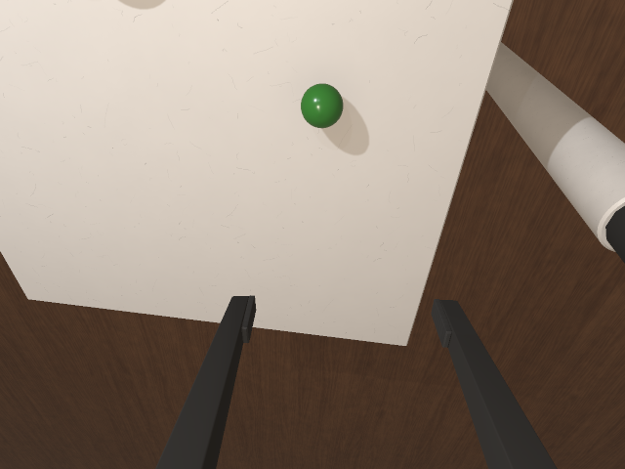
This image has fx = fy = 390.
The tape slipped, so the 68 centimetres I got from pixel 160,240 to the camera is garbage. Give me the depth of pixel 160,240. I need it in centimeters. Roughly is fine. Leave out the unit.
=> 56
